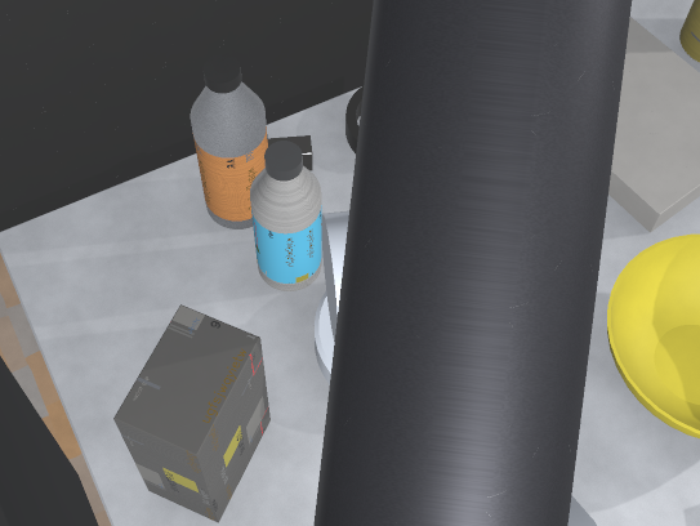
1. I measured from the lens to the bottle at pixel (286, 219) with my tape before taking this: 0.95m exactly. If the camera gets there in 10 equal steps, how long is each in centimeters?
9.5 centimeters
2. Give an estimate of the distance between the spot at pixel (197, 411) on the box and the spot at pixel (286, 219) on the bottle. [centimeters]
22.6 centimeters
